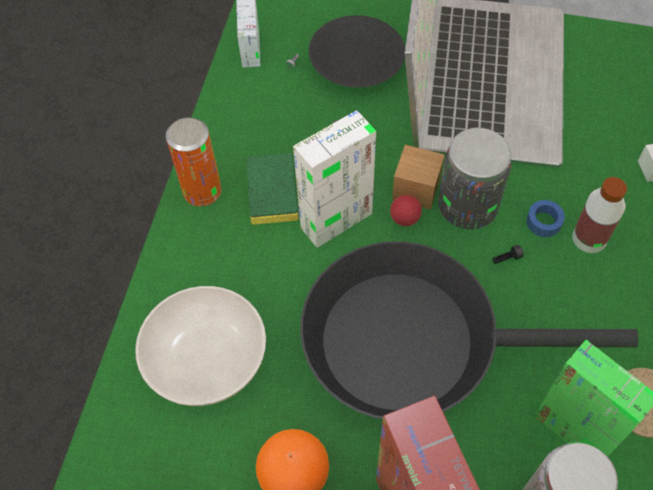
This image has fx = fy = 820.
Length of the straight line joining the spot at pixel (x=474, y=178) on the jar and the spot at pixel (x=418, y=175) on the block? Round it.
I'd say 0.1 m.

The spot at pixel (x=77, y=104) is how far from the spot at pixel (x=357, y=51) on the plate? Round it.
1.22 m

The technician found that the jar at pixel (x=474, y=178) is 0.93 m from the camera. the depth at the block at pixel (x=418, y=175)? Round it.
1.01 m.

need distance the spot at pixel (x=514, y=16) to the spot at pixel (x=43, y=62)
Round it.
1.38 m

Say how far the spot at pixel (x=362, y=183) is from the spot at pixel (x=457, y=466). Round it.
Straight line: 0.4 m.

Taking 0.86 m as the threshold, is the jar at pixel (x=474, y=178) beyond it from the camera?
Yes

